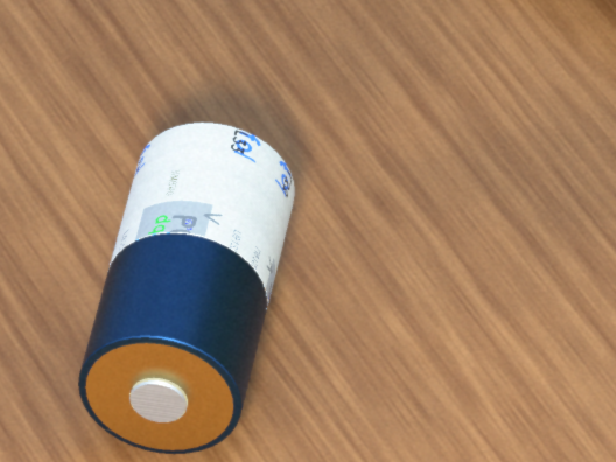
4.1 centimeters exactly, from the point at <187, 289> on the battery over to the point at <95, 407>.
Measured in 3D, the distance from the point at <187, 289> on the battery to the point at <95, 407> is 4.1 centimeters.
